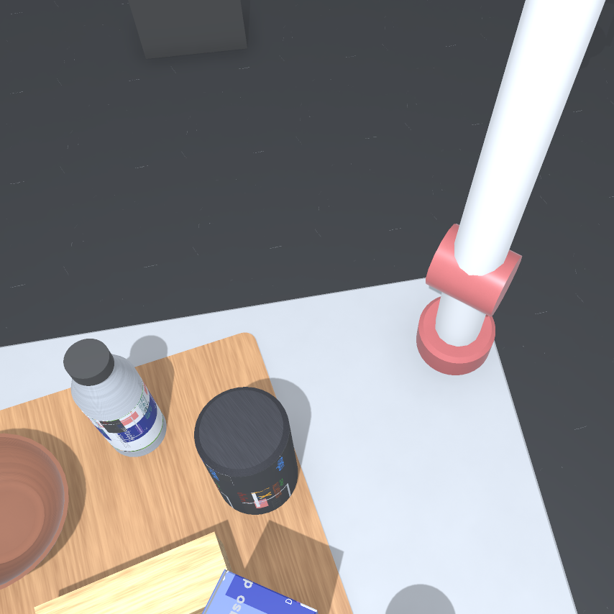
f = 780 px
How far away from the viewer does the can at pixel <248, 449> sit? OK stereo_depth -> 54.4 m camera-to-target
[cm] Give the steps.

54.4 m can't be right, so I'll go by the picture.
True size ≈ 6.2 cm
Edges: (202, 460), (292, 442)
Size in pixels = √((292 − 202)² + (460 − 442)²) = 92 px
Depth = focal length × true size / size in pixels = 780 × 6.2 / 92 = 52.6 cm
